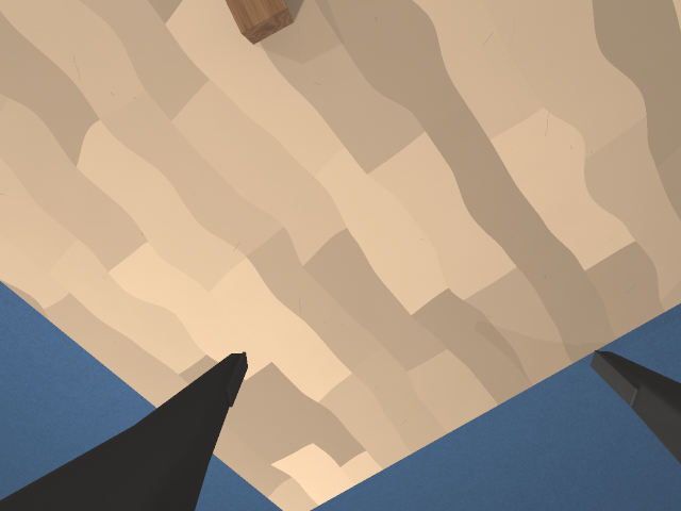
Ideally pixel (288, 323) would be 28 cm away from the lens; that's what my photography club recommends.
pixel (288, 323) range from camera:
22 cm.
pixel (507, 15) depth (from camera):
16.3 cm.
